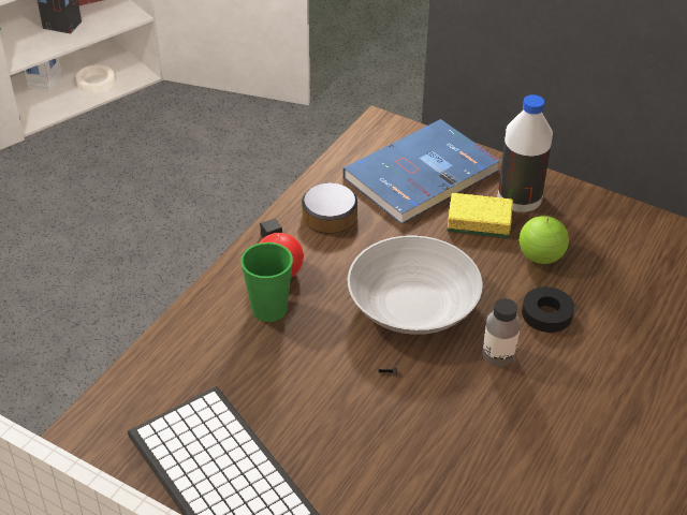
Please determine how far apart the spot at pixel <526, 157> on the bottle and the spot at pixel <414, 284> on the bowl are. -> approximately 0.26 m
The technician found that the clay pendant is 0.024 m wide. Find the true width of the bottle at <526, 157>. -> approximately 0.07 m
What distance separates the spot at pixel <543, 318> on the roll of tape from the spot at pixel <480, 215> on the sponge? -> approximately 0.22 m
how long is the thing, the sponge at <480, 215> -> approximately 0.09 m
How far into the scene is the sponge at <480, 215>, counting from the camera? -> approximately 1.71 m
